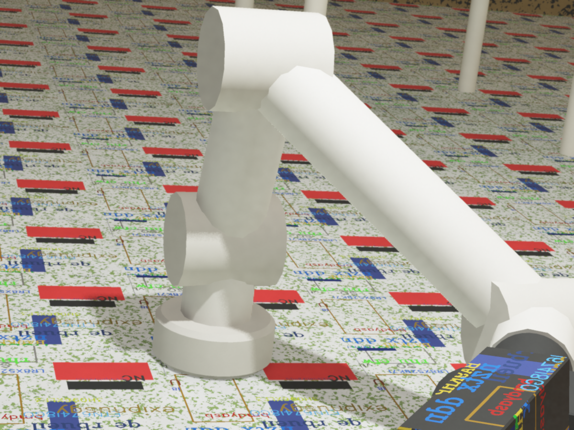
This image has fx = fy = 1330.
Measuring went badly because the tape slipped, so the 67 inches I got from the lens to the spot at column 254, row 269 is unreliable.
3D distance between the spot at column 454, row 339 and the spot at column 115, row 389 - 12 inches
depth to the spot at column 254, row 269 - 38 inches
